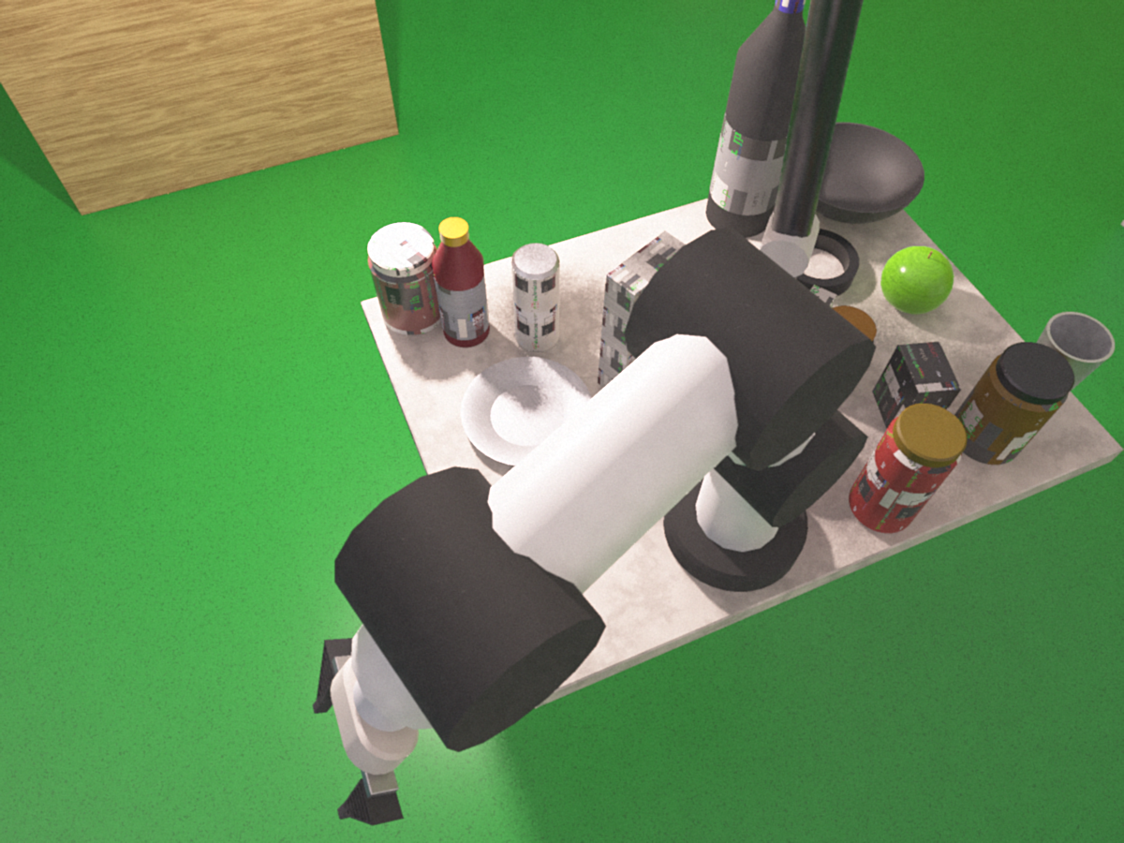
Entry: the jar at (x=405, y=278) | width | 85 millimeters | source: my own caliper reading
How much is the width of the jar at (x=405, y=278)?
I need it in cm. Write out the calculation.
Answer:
Actual size: about 8.5 cm, as given
So the width is 8.5 cm.
